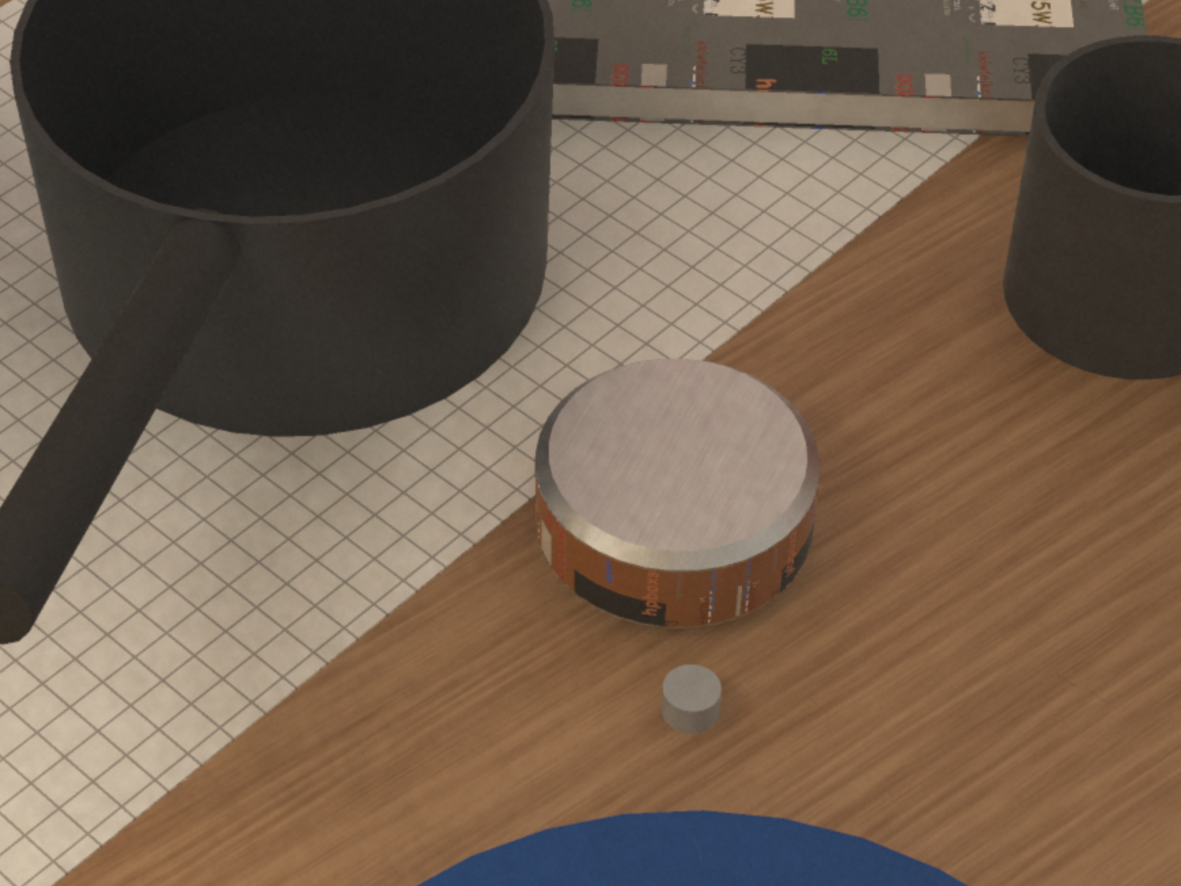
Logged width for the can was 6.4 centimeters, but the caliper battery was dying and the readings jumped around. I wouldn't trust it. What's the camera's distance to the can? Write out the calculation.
Real size ~ 8.3 cm
Edge pixels: (536, 493), (817, 493)
Apparent size = 817 - 536 = 281 px
Focal length ~ 2610 px
Distance = focal length * real size / apparent size = 2610 * 8.3 / 281 = 77.1 cm
